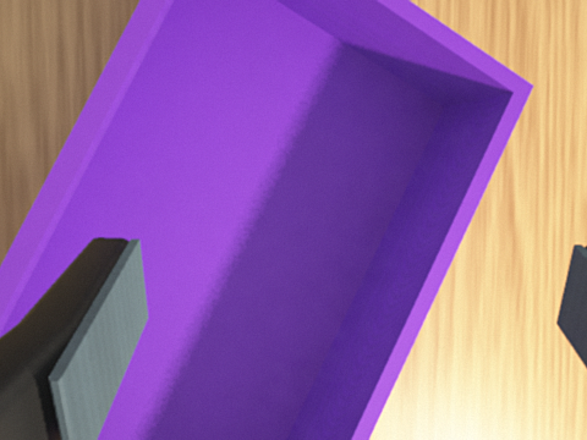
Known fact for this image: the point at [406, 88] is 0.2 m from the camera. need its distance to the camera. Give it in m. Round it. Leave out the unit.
0.2
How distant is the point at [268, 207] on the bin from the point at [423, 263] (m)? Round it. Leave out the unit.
0.05
